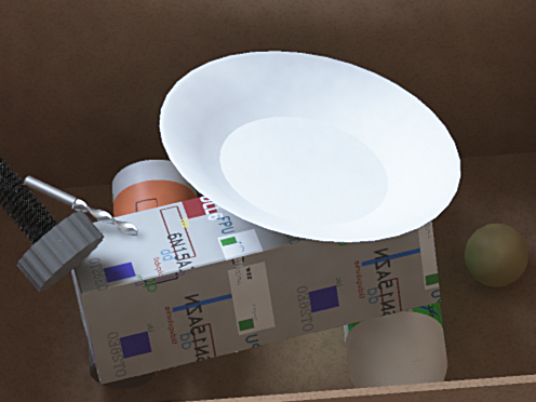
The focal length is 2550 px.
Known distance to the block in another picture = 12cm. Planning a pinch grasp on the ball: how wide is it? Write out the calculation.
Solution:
Distance from the camera ≈ 158.8 cm
Edge pixels: (465, 255), (527, 255)
Size in pixels = 527 - 465 = 62 px
True size = distance from the camera × size in pixels / focal length = 158.8 × 62 / 2550 = 3.9 cm
